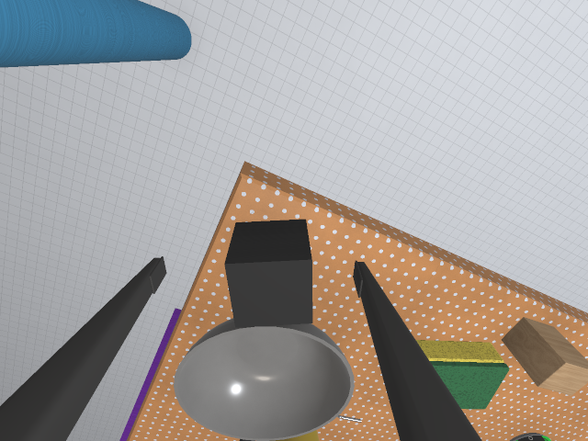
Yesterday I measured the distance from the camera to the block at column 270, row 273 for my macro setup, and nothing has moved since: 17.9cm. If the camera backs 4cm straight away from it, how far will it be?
21.9cm
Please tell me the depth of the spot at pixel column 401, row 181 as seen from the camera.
Approximately 87.1cm
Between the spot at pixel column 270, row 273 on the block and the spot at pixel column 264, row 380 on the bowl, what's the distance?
Approximately 16.1cm
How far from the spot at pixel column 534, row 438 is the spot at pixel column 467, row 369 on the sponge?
Approximately 19.8cm
